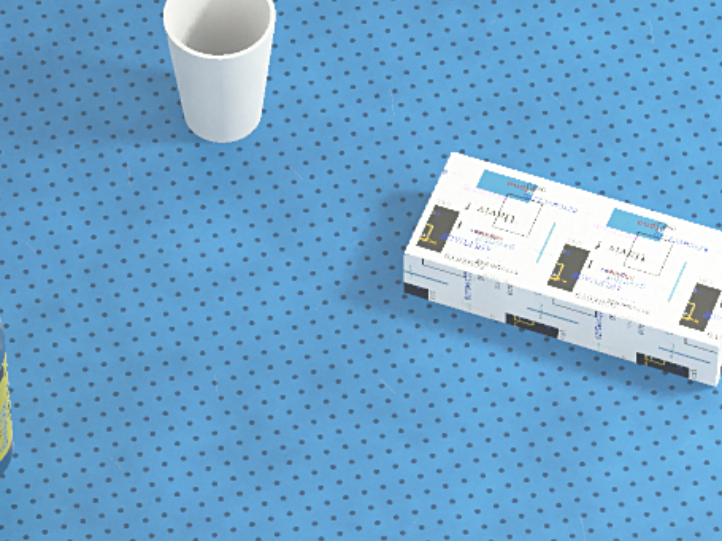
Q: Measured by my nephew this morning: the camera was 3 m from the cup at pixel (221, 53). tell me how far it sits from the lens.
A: 3 m
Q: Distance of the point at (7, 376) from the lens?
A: 2.85 m
